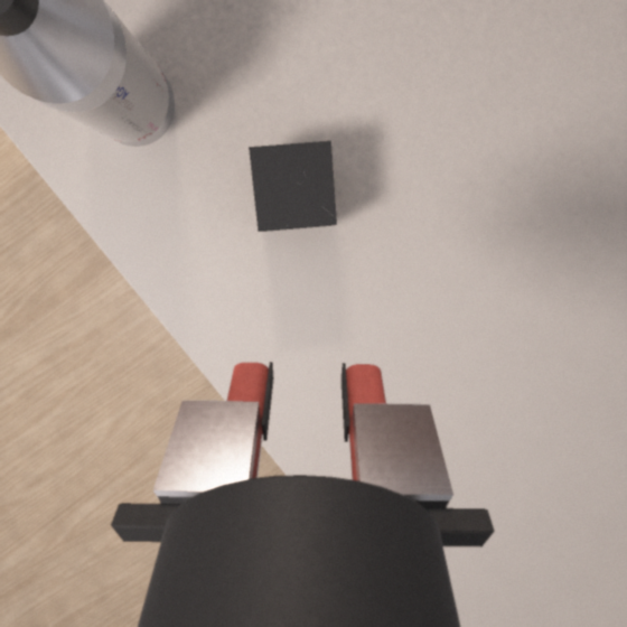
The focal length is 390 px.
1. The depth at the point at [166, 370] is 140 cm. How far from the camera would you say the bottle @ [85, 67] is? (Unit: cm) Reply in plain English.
It's 24.2 cm away.
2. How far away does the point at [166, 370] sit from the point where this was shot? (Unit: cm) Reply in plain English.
140 cm.
